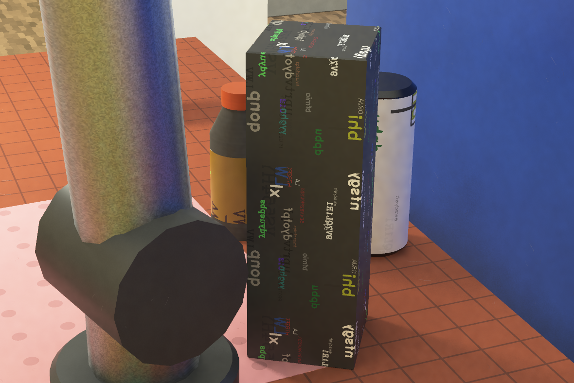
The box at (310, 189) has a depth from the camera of 0.644 m.
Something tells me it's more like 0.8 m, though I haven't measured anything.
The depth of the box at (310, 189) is 0.644 m.
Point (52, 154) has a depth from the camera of 1.014 m.
